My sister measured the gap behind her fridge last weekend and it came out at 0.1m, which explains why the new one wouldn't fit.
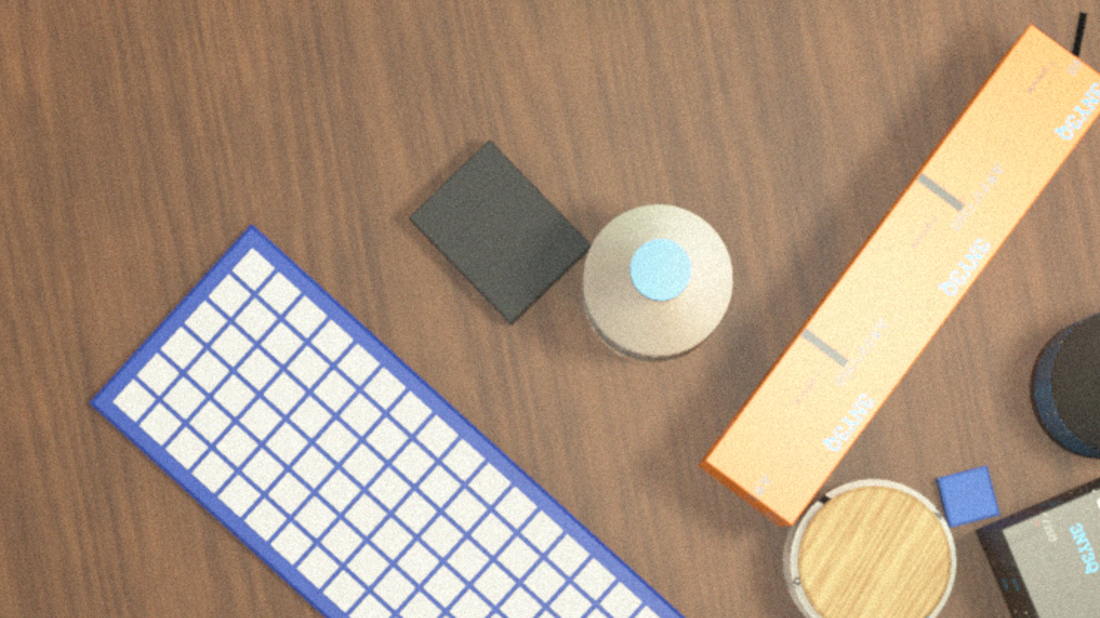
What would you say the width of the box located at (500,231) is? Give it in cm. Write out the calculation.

Depth: about 326.5 cm
Edge pixels: (449, 180), (551, 285)
Size in pixels = sqrt((551 - 449)^2 + (285 - 180)^2) = 146 px
Focal length: about 6150 px
True size = depth * size in pixels / focal length = 326.5 * 146 / 6150 = 7.8 cm
